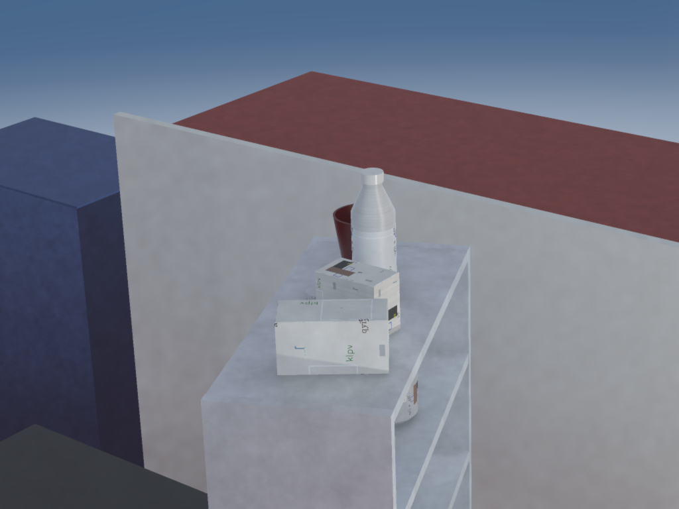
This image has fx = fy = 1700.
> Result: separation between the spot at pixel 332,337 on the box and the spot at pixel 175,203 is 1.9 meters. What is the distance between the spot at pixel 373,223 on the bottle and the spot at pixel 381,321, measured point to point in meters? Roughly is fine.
about 0.3 meters
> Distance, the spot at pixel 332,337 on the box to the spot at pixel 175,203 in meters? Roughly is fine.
1.9 meters
